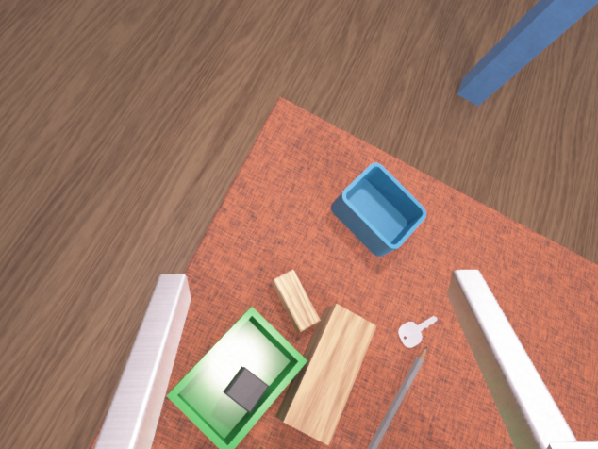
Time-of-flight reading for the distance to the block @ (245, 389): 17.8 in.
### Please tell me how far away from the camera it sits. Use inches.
17.8 in.

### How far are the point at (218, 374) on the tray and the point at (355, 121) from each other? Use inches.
52.8 in.

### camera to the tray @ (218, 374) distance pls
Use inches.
18.9 in.

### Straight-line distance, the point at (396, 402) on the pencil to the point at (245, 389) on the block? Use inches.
7.4 in.

